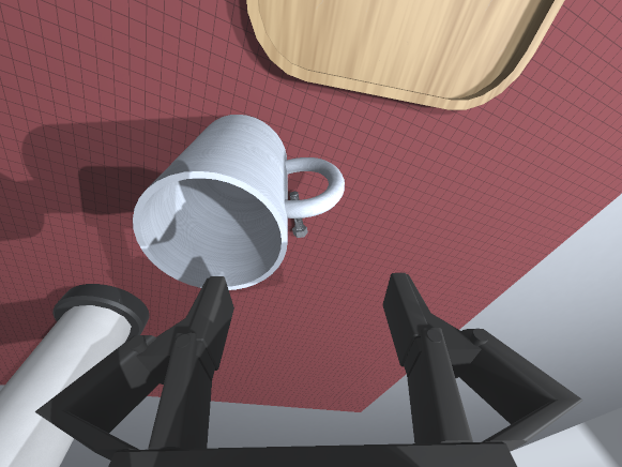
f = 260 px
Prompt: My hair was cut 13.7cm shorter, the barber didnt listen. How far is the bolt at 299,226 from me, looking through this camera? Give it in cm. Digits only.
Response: 24.3

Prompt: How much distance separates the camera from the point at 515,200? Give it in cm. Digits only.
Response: 25.6

